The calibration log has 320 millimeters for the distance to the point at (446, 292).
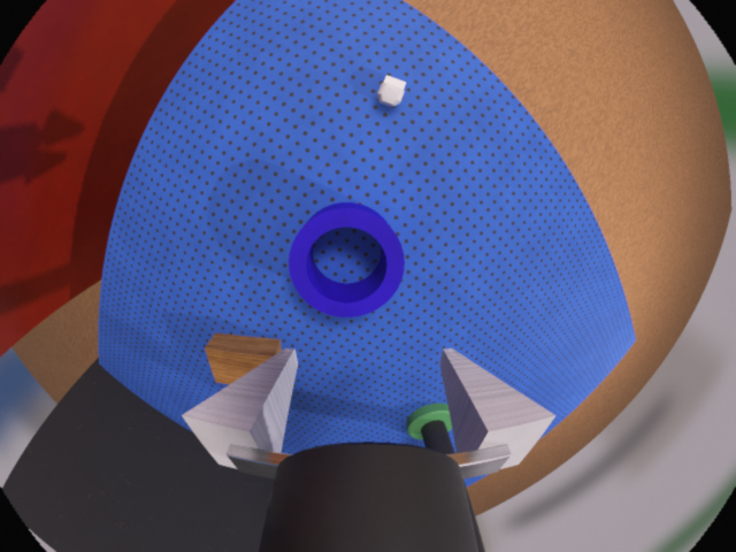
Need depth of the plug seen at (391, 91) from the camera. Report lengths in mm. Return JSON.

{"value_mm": 214}

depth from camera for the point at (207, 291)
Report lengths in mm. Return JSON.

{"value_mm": 296}

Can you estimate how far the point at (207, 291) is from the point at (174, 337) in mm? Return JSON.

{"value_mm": 119}

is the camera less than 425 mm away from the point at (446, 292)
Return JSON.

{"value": true}

